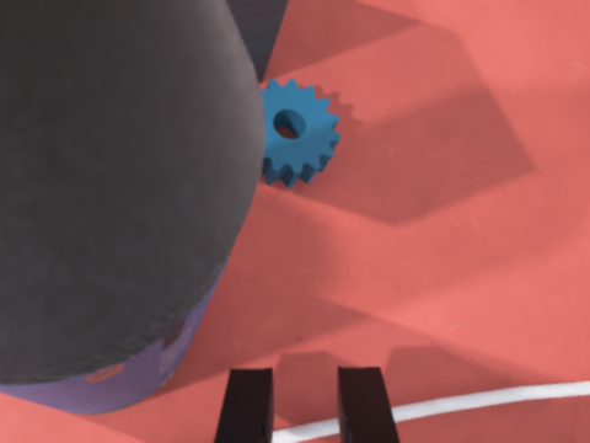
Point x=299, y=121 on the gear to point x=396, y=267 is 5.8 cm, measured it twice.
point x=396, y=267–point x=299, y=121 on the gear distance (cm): 5.8
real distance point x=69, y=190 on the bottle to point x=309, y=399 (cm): 14.6
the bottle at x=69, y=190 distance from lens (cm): 4
